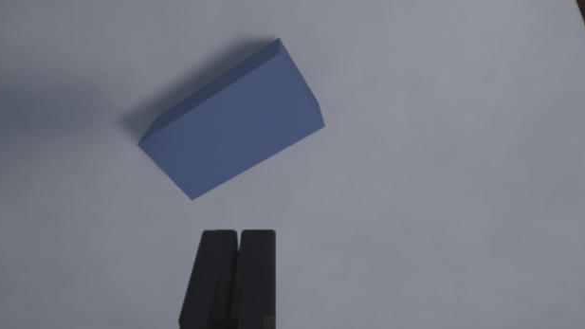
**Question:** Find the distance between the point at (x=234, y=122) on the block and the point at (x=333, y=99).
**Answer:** 66 mm

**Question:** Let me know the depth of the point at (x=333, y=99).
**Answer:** 212 mm

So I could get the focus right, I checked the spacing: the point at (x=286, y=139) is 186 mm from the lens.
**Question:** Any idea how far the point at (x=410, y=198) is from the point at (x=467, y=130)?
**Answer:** 61 mm

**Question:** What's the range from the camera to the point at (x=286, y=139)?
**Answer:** 186 mm

